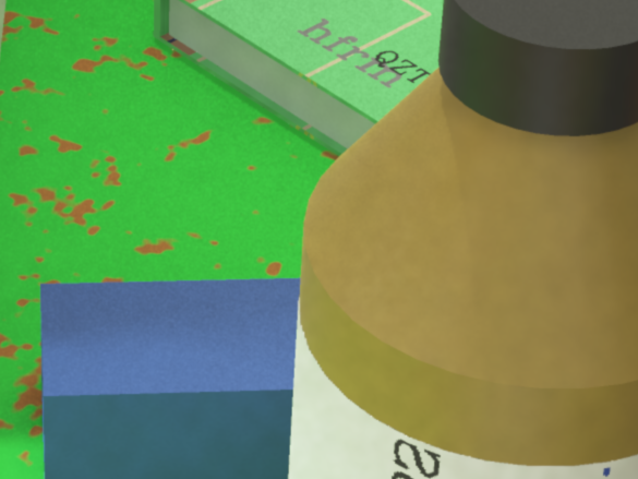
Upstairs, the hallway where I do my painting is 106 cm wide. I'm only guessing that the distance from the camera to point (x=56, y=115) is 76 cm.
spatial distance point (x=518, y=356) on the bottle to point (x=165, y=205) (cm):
19
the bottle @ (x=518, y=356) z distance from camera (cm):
35
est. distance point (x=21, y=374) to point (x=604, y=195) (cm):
17
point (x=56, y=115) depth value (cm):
55
